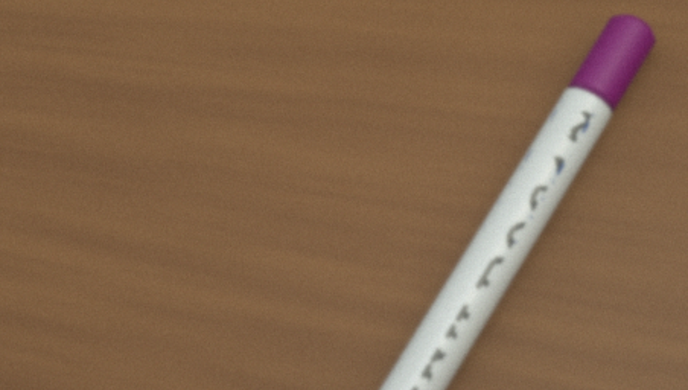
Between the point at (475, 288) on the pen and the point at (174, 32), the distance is 3 inches.
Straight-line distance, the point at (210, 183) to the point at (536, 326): 2.2 inches.
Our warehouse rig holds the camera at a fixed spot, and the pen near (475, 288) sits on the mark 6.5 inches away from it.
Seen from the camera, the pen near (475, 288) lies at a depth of 6.5 inches.
